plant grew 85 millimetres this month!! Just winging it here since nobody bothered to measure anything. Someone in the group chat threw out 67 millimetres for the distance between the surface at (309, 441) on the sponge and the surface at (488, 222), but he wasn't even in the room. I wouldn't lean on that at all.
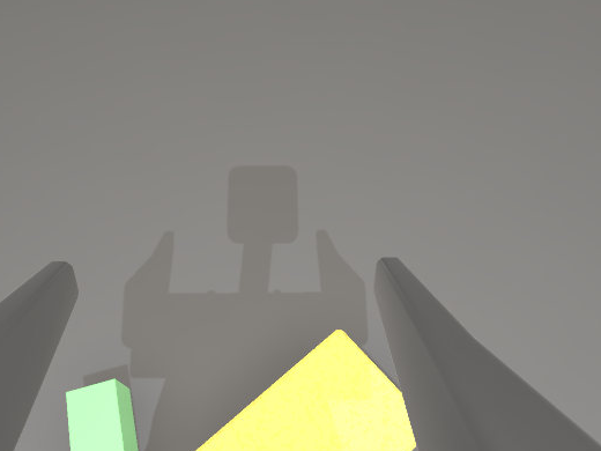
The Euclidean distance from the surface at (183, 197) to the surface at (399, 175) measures 159 millimetres.
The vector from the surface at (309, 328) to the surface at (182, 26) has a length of 303 millimetres.
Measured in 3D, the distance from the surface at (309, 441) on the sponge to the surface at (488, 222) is 199 millimetres.
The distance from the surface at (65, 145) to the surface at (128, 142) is 50 millimetres.
